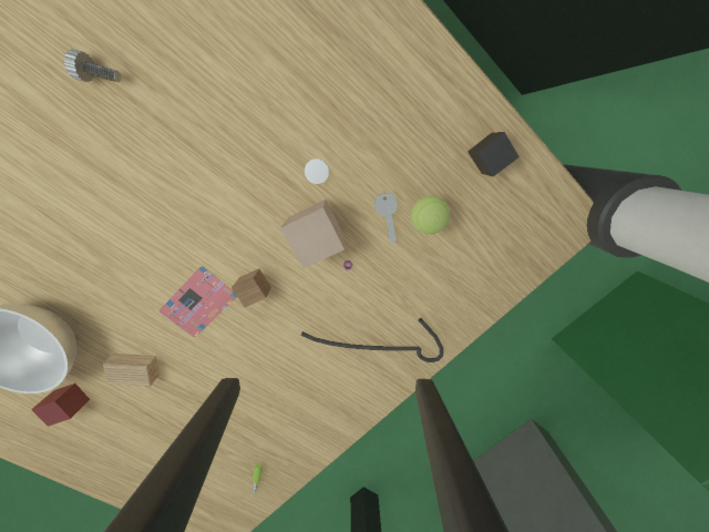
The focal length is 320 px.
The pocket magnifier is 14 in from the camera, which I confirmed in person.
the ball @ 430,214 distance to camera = 12.2 in
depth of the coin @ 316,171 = 12.9 in
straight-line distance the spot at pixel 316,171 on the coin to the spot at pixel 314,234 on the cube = 2.8 in
